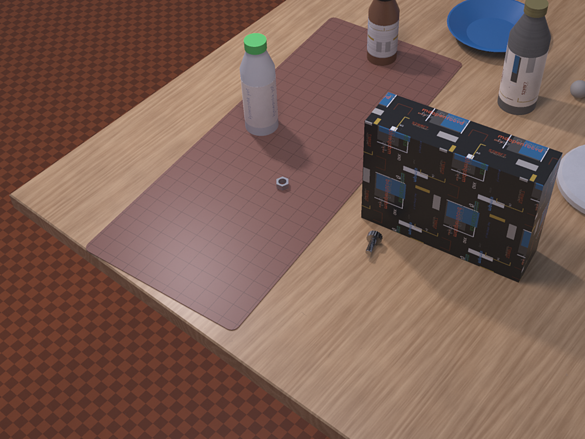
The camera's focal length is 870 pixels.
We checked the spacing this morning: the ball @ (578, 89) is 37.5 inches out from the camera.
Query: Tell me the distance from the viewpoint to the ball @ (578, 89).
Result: 37.5 inches.
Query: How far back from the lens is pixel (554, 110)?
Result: 37.6 inches.
